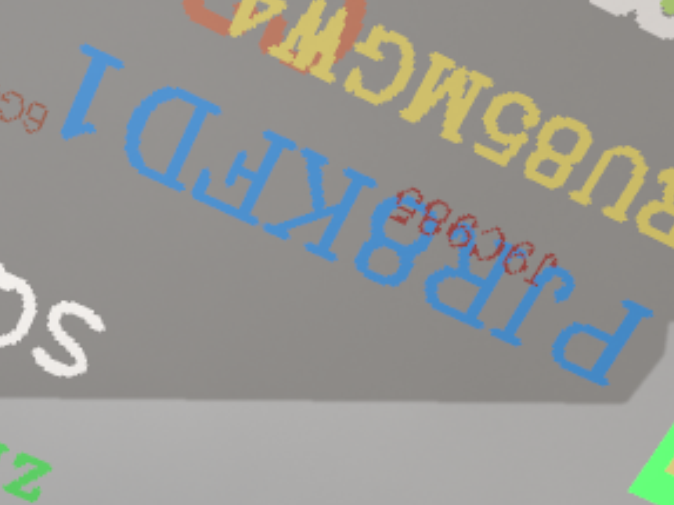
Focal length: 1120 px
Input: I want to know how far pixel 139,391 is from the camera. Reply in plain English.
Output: Seen from the camera, pixel 139,391 lies at a depth of 17.3 cm.
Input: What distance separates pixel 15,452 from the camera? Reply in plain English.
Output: Pixel 15,452 sits 17.5 cm from the camera.
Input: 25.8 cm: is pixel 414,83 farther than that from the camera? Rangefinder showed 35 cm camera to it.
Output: yes
